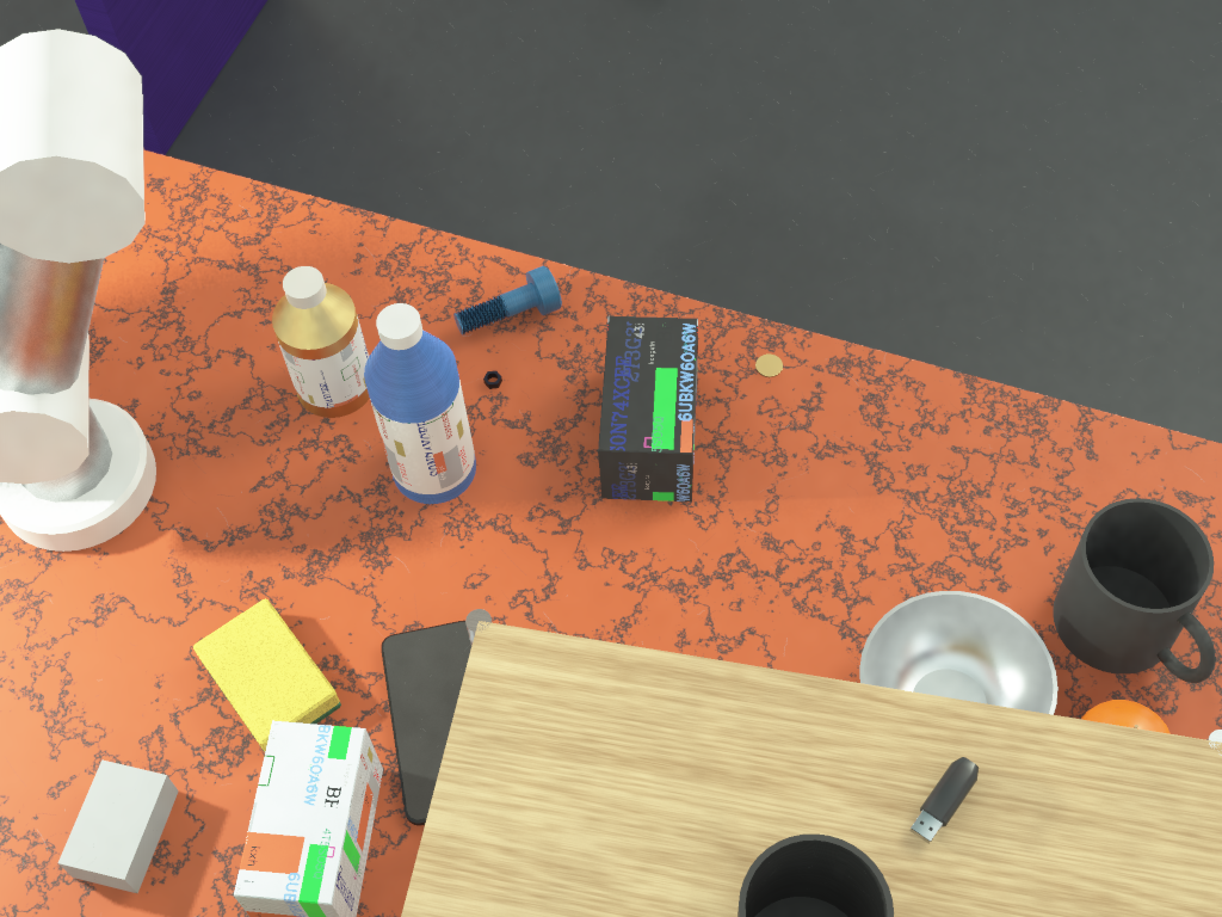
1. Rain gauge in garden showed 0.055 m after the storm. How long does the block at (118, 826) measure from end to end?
0.08 m
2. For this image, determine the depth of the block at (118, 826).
1.11 m
